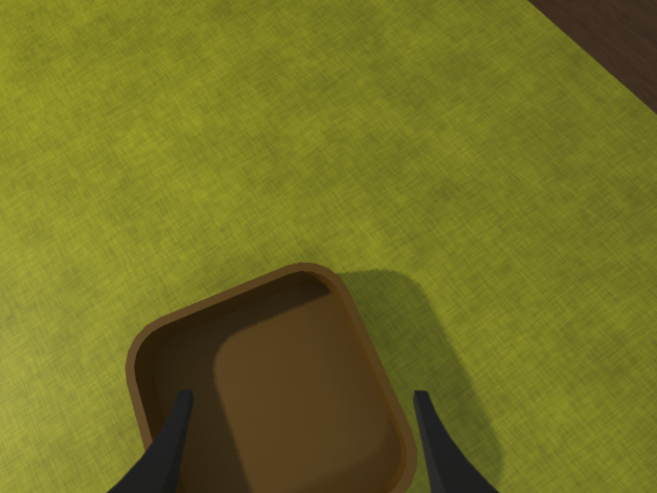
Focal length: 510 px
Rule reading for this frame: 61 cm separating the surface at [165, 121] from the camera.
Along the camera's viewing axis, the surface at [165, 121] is 61 cm out.
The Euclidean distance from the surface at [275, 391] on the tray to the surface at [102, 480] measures 18.8 cm.
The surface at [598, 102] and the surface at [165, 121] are 50.1 cm apart.
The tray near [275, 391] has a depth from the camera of 50 cm.
